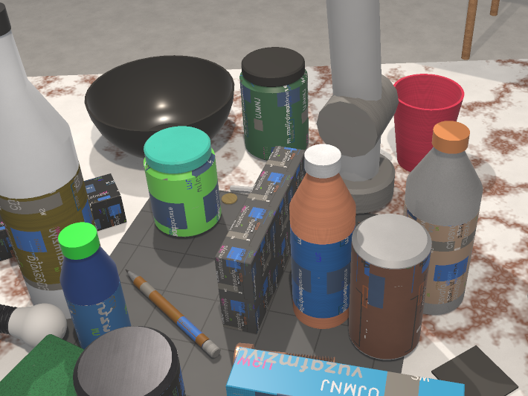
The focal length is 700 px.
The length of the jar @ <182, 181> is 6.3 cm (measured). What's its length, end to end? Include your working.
Physical size = 6.3 cm (from the question)
There's nothing to calculate: the length is 6.3 cm.
